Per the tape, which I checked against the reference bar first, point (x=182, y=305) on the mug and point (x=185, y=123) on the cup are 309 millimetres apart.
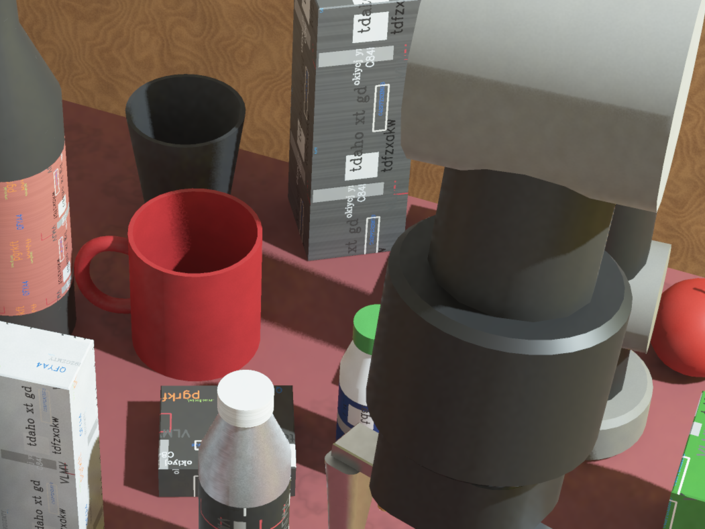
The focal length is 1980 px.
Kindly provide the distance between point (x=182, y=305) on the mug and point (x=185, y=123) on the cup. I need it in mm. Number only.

309

